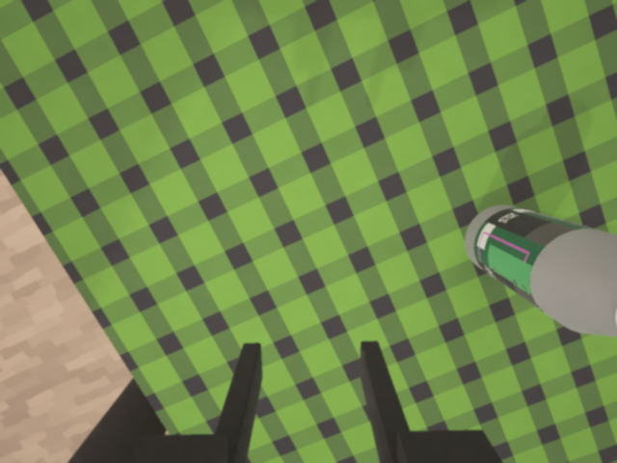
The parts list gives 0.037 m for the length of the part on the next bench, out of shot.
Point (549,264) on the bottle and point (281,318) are 0.177 m apart.
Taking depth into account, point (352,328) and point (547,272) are 0.142 m apart.
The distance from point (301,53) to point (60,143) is 0.173 m.
